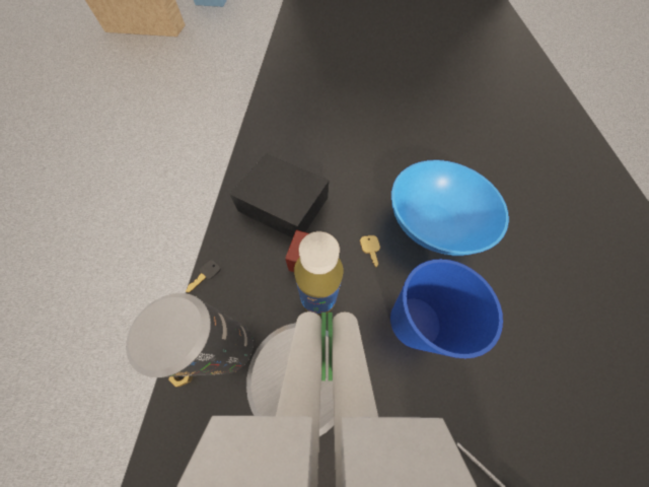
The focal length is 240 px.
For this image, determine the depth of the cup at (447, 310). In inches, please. About 10.9 inches.
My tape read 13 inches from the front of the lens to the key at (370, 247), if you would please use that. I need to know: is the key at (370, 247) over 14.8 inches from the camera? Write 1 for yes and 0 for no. 0
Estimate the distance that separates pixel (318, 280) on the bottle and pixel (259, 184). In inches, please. About 7.6 inches.
